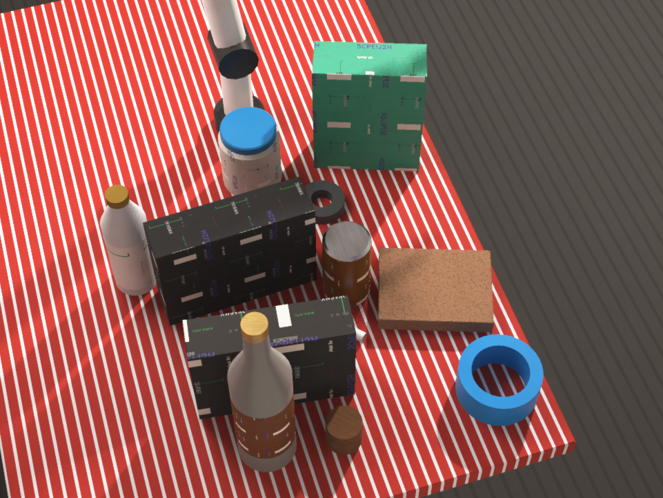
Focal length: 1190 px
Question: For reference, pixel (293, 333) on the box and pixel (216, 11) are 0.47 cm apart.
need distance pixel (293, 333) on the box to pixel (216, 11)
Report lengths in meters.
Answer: That 0.47 cm doesn't fit this picture. I'd estimate 0.47 meters.

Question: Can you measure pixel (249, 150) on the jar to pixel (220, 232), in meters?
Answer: 0.19 meters

